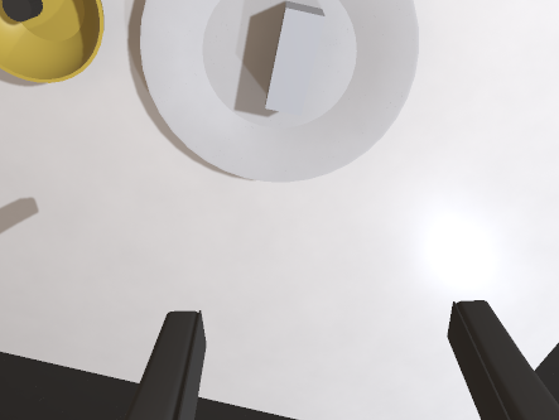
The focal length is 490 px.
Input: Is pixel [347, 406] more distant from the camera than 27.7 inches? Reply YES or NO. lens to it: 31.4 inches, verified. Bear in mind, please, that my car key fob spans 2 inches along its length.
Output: YES
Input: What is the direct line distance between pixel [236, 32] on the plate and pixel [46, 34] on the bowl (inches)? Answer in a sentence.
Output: It comes to 7.7 inches.
